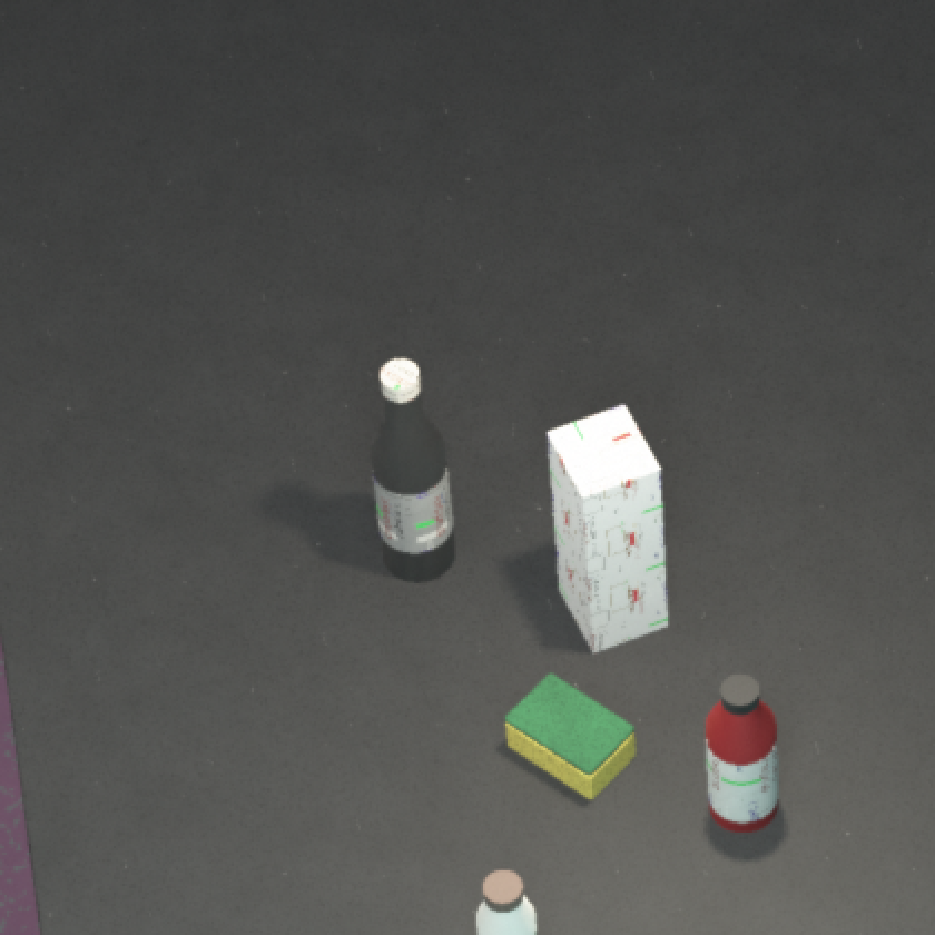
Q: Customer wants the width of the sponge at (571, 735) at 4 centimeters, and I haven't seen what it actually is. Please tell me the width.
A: Approximately 7 centimeters.
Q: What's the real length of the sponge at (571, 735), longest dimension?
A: Approximately 10 centimeters.
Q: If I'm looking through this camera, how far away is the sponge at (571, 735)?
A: Approximately 431 centimeters.
